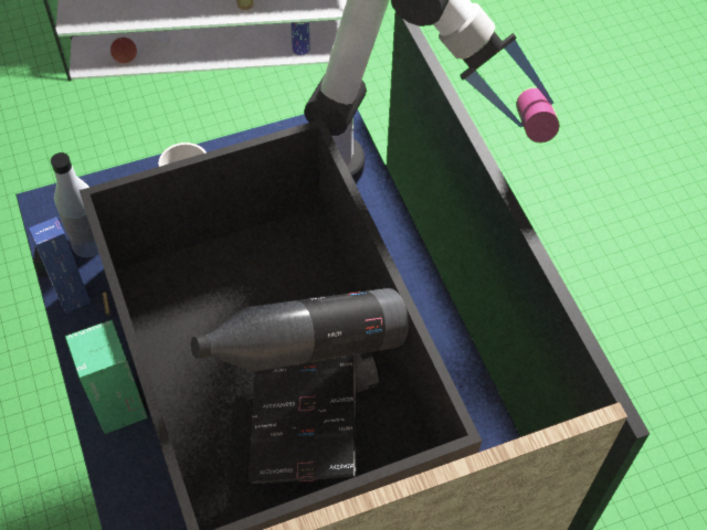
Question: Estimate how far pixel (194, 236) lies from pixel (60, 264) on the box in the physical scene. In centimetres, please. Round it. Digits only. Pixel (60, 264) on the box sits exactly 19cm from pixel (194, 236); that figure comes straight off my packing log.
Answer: 19

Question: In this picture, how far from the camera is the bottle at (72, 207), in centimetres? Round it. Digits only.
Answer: 130

